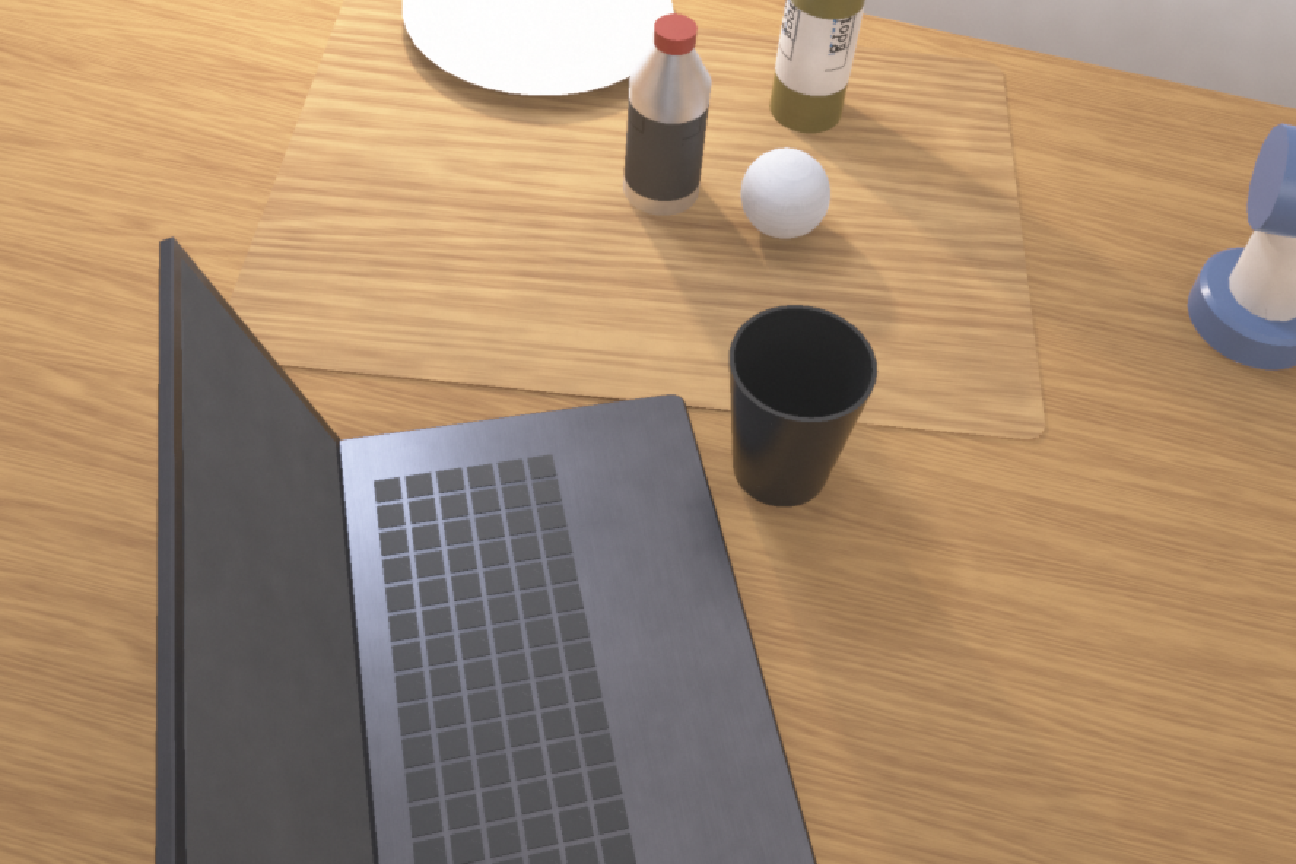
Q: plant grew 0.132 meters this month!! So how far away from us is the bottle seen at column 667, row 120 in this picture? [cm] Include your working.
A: True size ≈ 5.6 cm
Edge pixels: (628, 109), (706, 118)
Apparent size = √((706 − 628)² + (118 − 109)²) = 79 px
Focal length ≈ 1440 px
Distance = focal length × true size / apparent size = 1440 × 5.6 / 79 = 102.1 cm
